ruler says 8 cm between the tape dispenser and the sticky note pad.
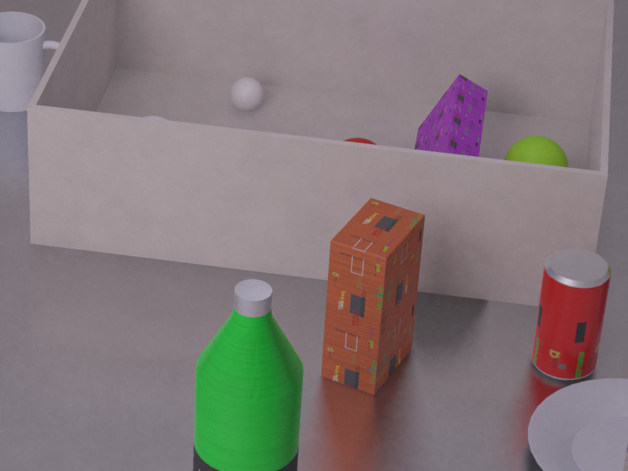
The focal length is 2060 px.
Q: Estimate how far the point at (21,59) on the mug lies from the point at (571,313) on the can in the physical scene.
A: 77 cm
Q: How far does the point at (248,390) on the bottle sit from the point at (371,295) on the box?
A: 35 cm
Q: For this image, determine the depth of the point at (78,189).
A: 218 cm
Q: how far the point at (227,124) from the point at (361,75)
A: 18 cm
